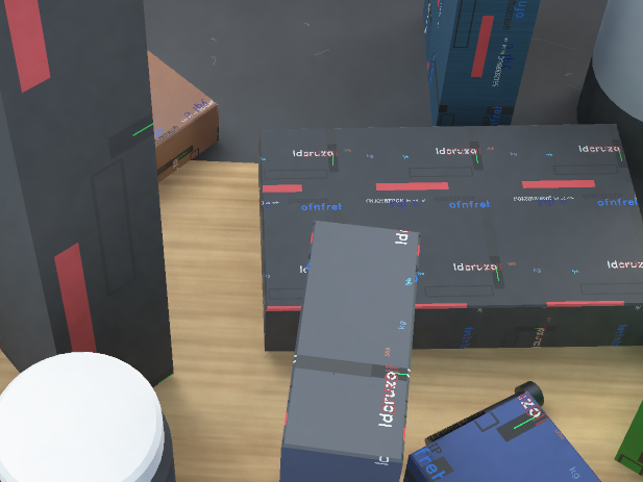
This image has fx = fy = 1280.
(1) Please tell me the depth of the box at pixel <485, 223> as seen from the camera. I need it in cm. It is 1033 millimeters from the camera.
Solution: 103.3 centimeters.
